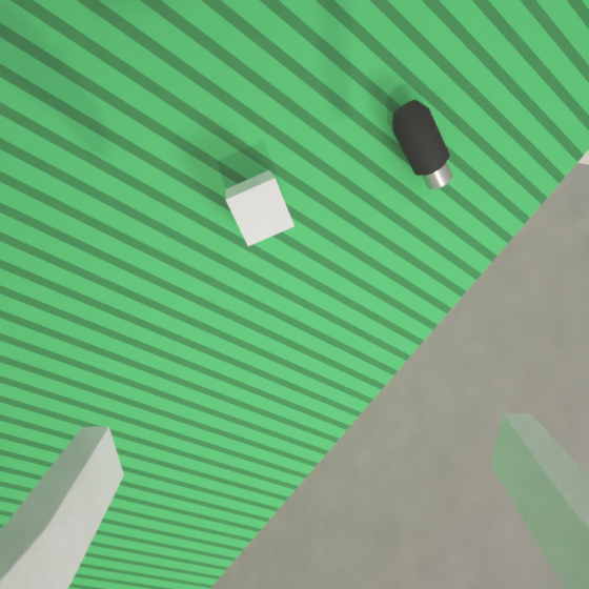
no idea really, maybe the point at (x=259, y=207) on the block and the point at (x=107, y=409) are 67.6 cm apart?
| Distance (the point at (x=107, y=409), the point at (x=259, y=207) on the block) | 18.2 cm. |
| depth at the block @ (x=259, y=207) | 19.1 cm. |
